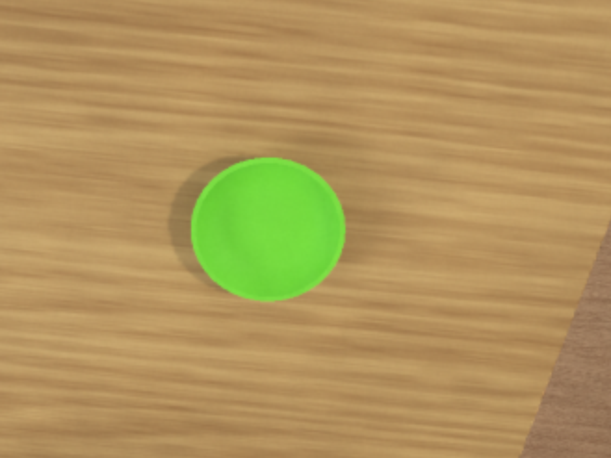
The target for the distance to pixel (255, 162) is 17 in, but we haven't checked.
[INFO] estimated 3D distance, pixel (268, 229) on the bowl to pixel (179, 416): 6 in
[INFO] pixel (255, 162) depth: 14 in
